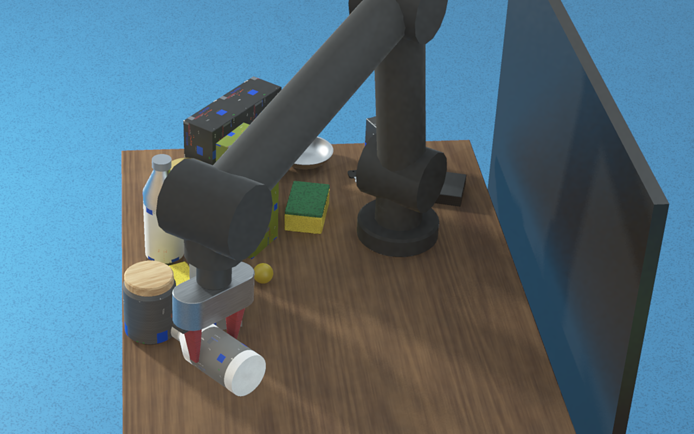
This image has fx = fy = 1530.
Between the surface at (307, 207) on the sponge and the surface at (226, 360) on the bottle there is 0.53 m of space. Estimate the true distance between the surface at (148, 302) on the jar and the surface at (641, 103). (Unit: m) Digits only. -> 2.49
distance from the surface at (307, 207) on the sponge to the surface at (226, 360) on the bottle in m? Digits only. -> 0.53
